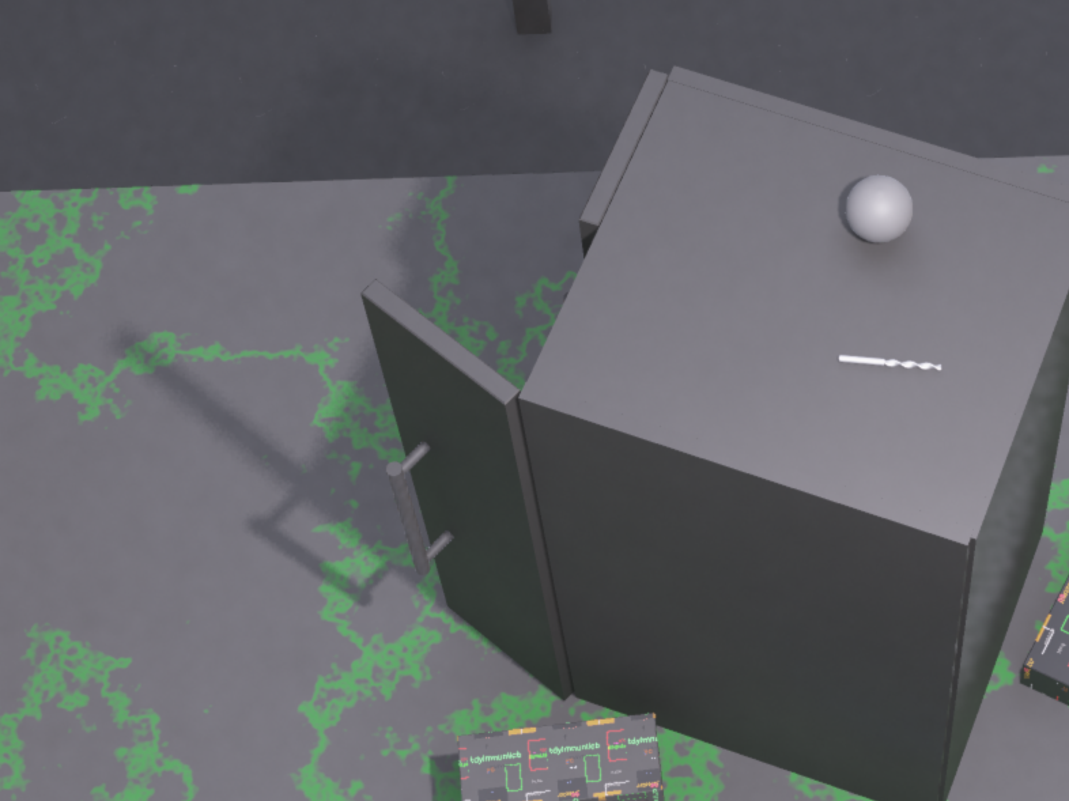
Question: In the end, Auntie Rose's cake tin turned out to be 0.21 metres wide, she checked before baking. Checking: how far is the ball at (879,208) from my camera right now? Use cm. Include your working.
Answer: True size ≈ 4.1 cm
Opposite edges: (846, 209), (911, 209)
Size in the image = 911 - 846 = 65 px
Focal length ≈ 2800 px
Depth = focal length × true size / size in the image = 2800 × 4.1 / 65 = 176.6 cm
